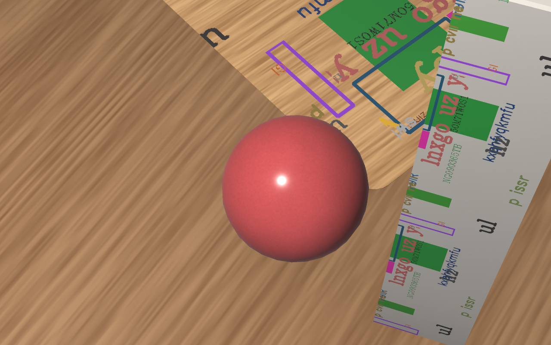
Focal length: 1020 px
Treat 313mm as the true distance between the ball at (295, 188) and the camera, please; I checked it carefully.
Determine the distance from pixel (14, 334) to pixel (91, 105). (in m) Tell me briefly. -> 0.094 m
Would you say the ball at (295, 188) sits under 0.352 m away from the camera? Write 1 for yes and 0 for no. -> 1
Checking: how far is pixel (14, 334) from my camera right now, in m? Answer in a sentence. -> That's 0.333 m.
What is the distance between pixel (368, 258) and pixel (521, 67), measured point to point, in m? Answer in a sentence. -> It comes to 0.147 m.
